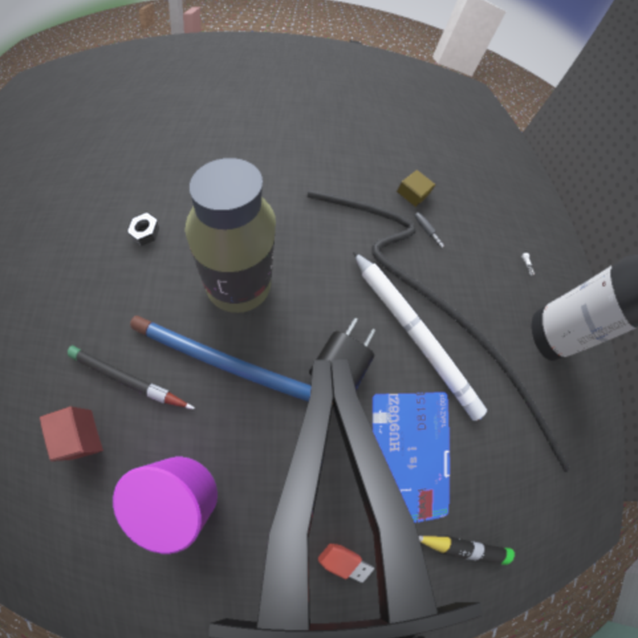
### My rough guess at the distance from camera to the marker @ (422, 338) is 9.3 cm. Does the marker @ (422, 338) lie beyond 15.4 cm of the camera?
yes

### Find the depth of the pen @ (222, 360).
16.8 cm

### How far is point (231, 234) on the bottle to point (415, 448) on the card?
16.3 cm

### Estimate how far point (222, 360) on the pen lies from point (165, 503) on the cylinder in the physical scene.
8.6 cm

